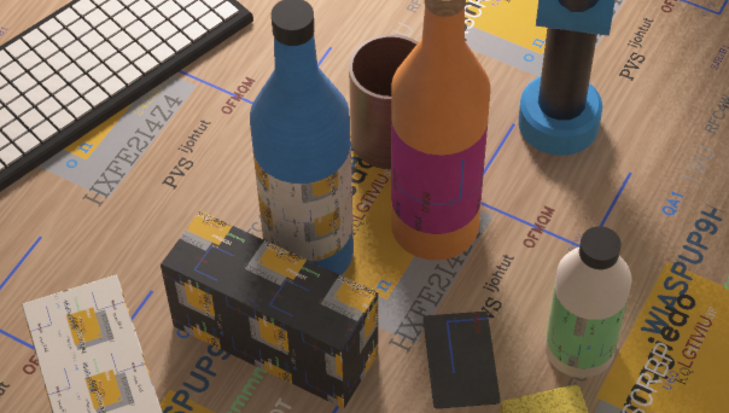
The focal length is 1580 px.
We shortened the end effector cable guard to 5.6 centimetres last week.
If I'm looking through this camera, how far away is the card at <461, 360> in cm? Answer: 128.4 centimetres.
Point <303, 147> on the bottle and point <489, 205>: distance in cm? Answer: 25.7 centimetres.
